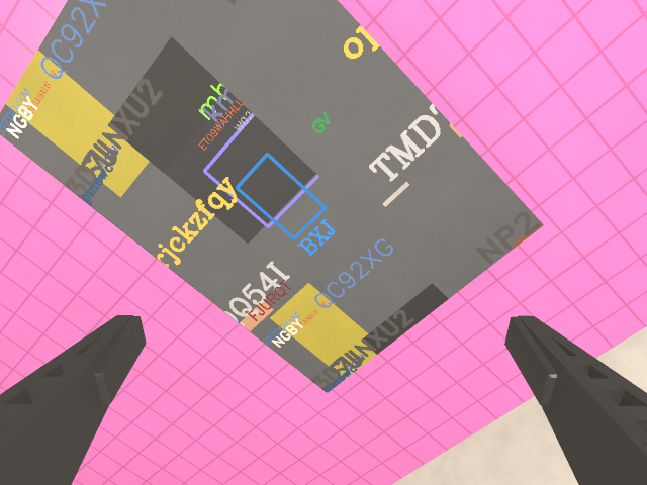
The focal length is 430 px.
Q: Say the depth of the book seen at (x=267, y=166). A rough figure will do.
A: Roughly 20 cm
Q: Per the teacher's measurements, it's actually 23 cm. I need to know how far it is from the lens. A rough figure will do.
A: 23 cm
